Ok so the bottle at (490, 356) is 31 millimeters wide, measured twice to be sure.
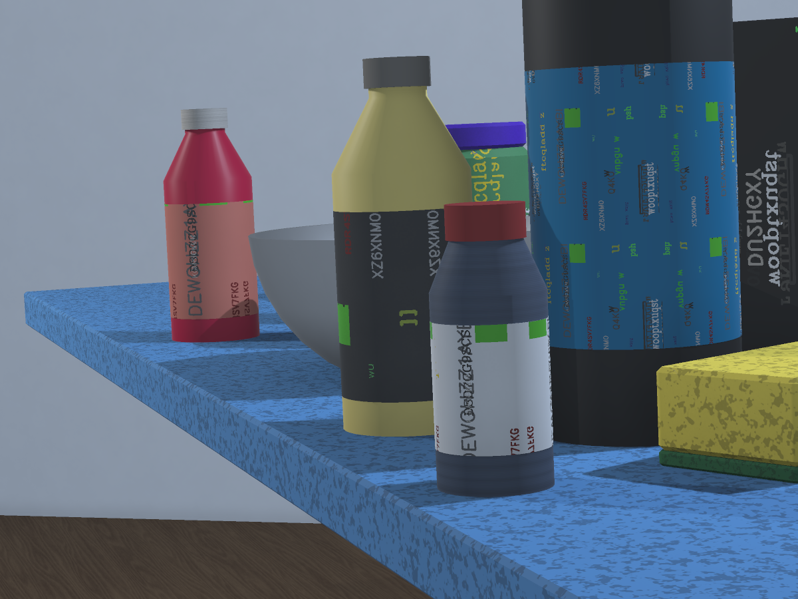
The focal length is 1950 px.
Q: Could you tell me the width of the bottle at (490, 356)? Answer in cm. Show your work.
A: Actual size ≈ 3.1 cm (from the question)
No estimate is needed, so the answer is 3.1 cm.
